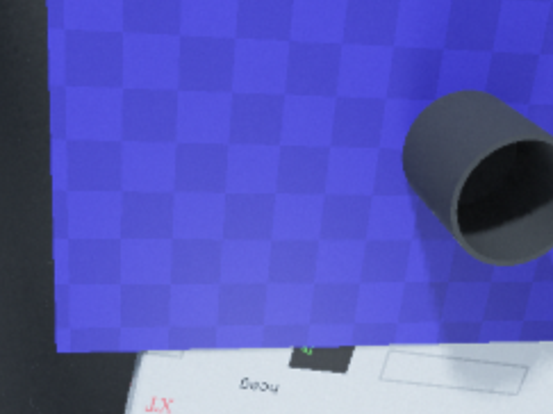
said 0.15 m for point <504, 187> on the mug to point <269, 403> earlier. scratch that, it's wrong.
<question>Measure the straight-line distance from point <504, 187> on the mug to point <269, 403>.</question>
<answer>0.193 m.</answer>
